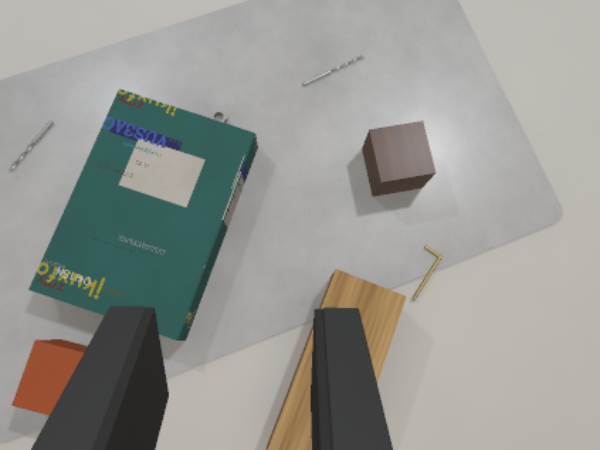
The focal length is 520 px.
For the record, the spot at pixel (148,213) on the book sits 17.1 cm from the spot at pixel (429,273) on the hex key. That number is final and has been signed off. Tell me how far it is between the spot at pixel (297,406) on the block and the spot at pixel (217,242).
It comes to 10.2 cm.
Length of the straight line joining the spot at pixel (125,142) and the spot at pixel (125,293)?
8.8 cm
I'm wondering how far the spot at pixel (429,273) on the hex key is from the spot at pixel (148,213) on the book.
17.1 cm, going by the figure you gave.
